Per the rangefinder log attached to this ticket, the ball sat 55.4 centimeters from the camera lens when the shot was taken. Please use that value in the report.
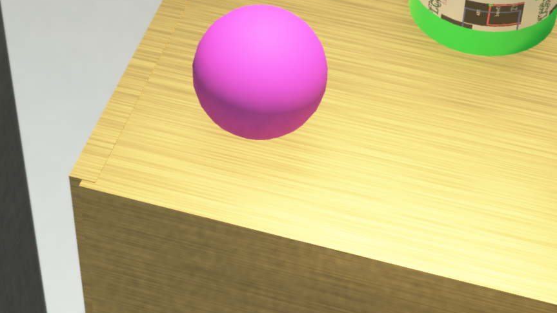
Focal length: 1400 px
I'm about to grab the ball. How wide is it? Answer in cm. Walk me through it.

Distance from the camera ~ 55.4 cm (as stated)
Endpoints: (212, 24), (307, 119)
Size in pixels = sqrt((307 - 212)**2 + (119 - 24)**2) = 134 px
Actual size = distance from the camera * size in pixels / focal length = 55.4 * 134 / 1400 = 5.3 cm
